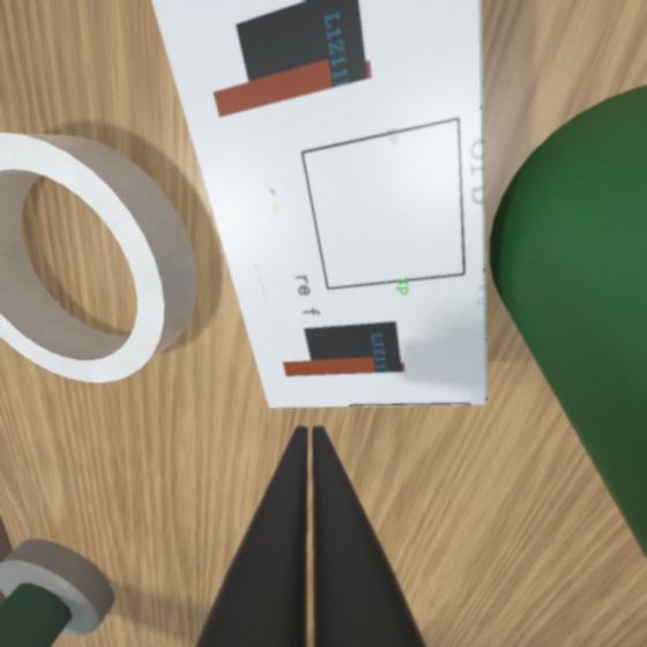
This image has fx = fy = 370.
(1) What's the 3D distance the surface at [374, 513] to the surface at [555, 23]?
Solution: about 0.204 metres
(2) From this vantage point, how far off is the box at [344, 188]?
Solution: about 0.101 metres
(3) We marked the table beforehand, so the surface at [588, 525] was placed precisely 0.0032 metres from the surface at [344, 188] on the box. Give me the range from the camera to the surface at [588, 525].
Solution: about 0.165 metres
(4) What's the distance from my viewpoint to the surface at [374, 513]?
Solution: about 0.192 metres
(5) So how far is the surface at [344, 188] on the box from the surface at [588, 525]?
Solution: 0.0032 metres can't be right. It looks like about 0.18 metres.
